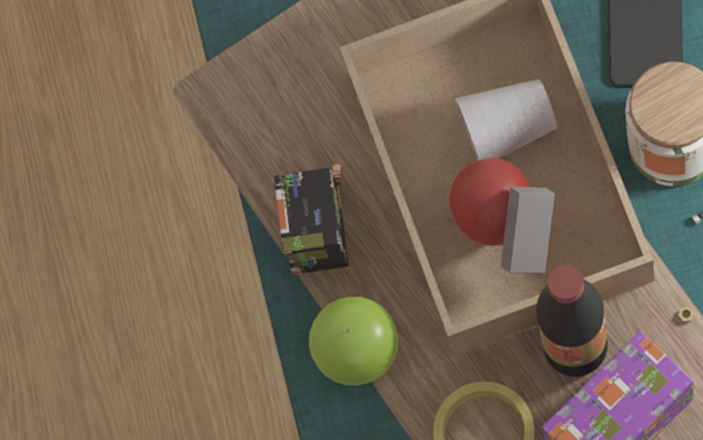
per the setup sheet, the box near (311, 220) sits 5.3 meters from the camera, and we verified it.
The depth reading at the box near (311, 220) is 5.3 meters.
